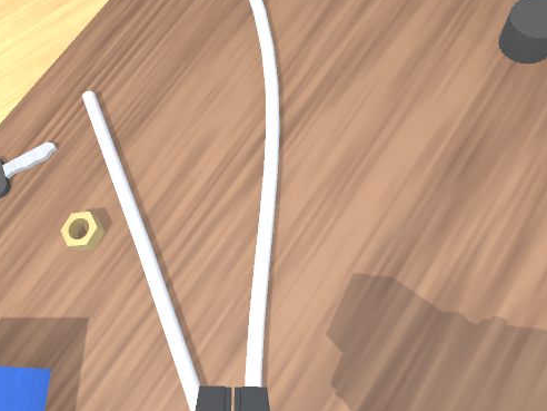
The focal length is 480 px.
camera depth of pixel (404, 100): 230 mm
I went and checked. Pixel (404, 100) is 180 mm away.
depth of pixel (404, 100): 180 mm
